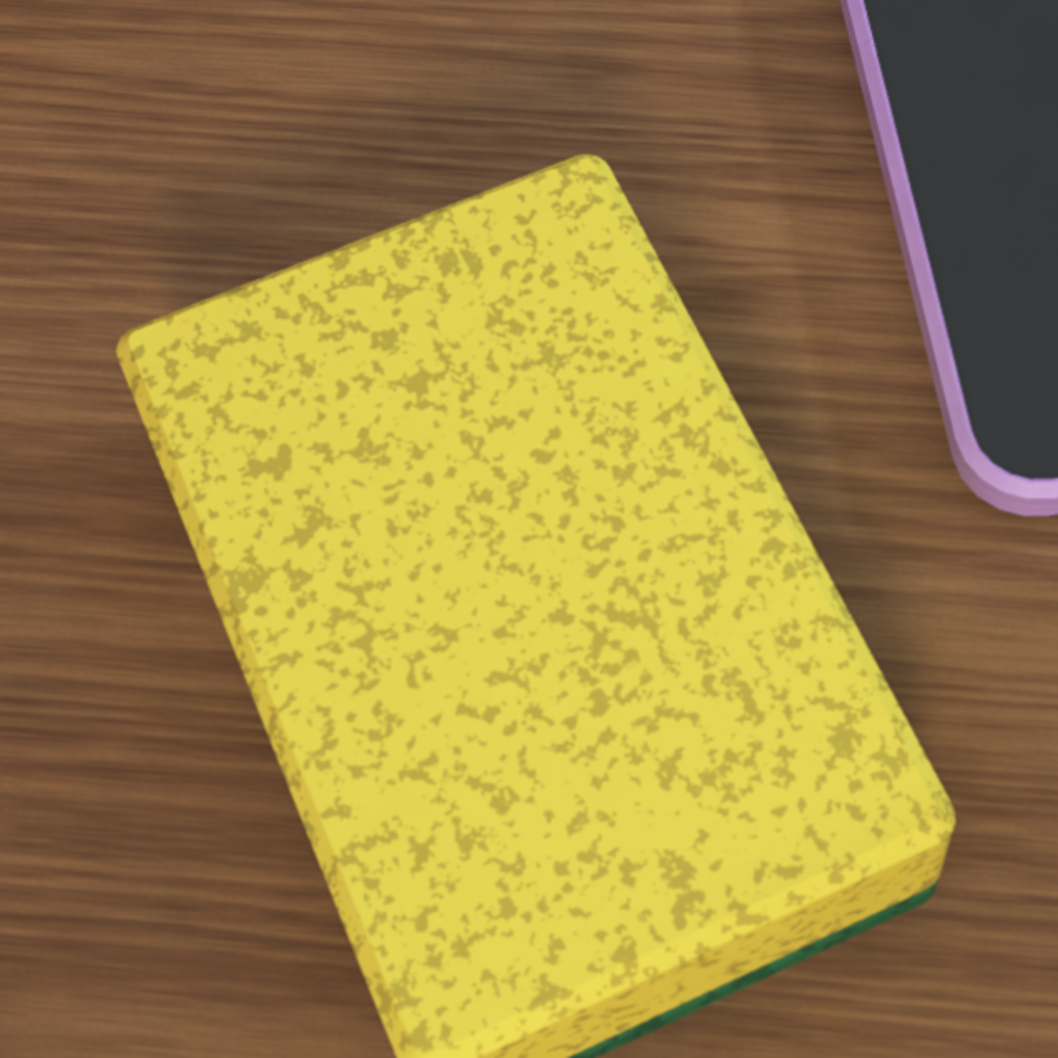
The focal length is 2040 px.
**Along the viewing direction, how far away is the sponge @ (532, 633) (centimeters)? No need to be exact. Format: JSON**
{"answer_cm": 23}

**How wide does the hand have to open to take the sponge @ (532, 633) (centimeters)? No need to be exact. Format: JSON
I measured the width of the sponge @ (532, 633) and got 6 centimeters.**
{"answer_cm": 6}

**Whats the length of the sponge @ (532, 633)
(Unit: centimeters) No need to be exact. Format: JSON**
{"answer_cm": 10}

